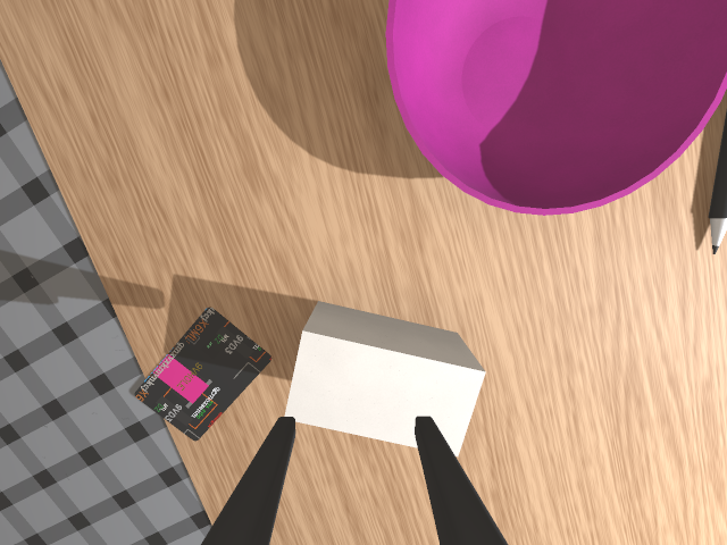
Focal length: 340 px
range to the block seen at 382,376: 17 cm
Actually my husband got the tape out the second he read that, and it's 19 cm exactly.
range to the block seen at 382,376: 19 cm
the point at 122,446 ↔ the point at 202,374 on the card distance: 10 cm
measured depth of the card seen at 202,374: 26 cm
